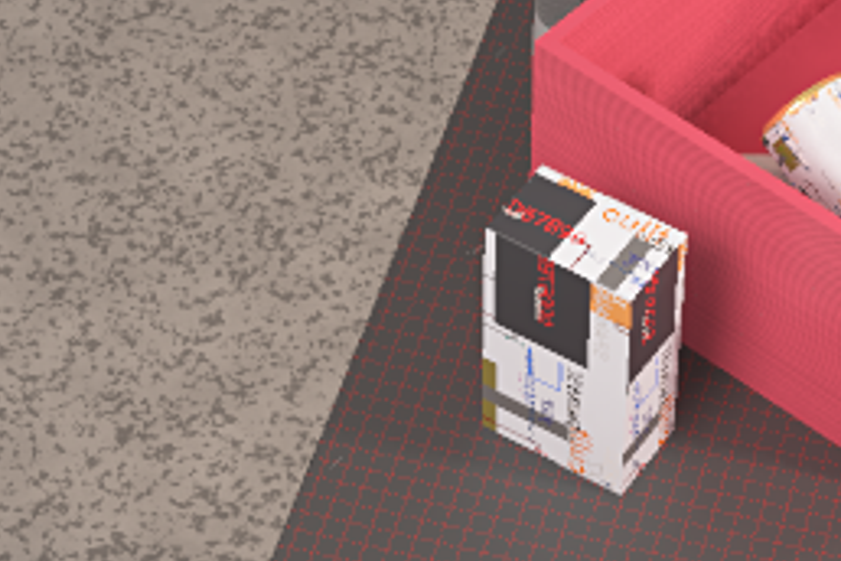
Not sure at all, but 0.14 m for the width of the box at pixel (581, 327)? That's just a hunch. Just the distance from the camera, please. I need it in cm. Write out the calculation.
Physical size ≈ 10.9 cm
Endpoints: (483, 324), (675, 337)
Size in the image = √((675 − 483)² + (337 − 324)²) = 192 px
Focal length ≈ 4080 px
Distance from the camera = focal length × physical size / size in the image = 4080 × 10.9 / 192 = 231.6 cm
